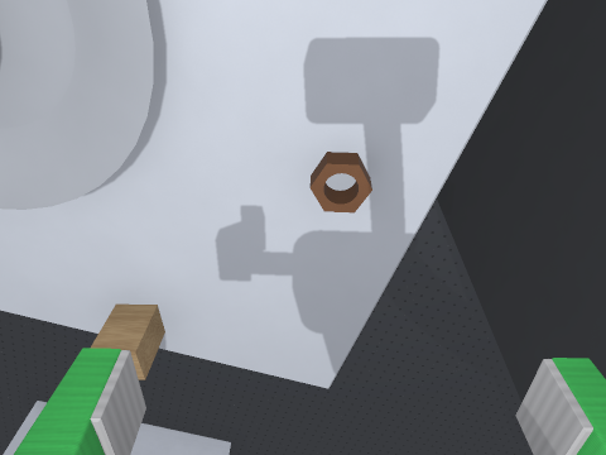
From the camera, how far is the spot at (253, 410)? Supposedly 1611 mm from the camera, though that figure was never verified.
1805 mm.
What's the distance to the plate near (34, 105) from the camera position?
247 mm.
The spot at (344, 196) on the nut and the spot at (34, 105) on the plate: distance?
189 mm.
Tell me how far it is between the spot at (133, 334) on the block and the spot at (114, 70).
185 mm.
